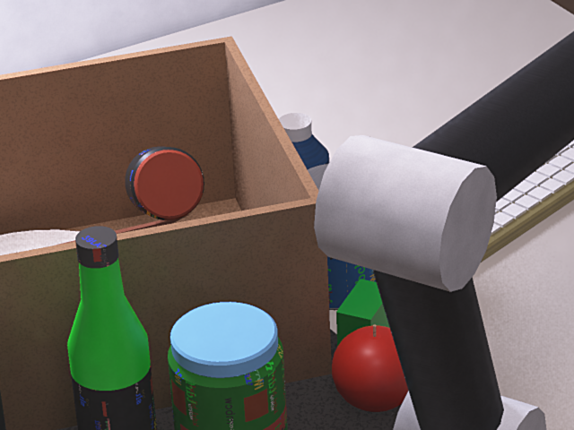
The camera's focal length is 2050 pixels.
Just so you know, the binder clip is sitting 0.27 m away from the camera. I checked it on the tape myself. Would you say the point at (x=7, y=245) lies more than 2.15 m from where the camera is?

No

